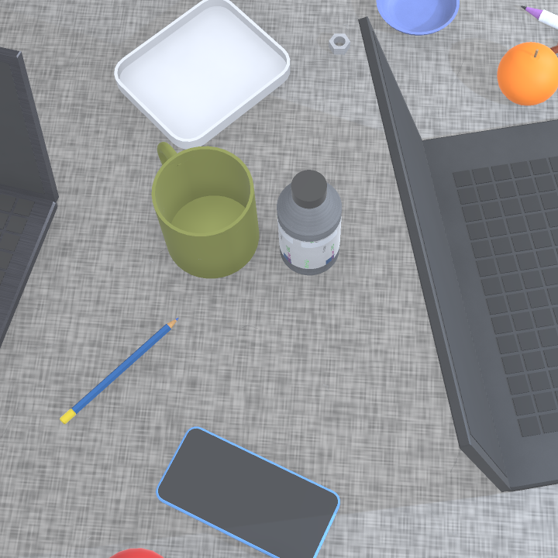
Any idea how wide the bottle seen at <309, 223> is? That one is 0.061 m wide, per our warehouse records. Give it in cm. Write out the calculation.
True span = 6.1 cm (from the question)
So the width is 6.1 cm.
